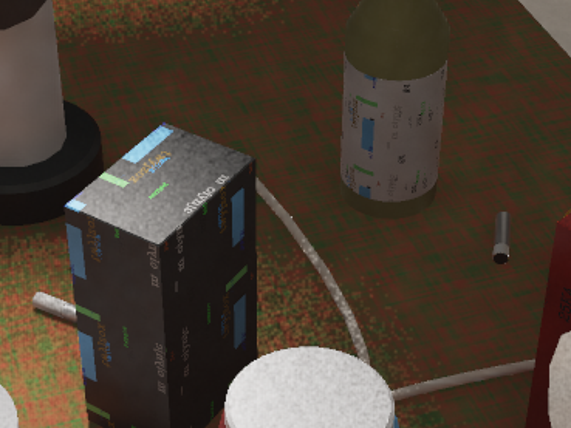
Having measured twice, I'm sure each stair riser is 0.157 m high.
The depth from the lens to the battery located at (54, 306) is 0.963 m.
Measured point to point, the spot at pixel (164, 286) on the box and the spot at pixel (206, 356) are 0.086 m apart.
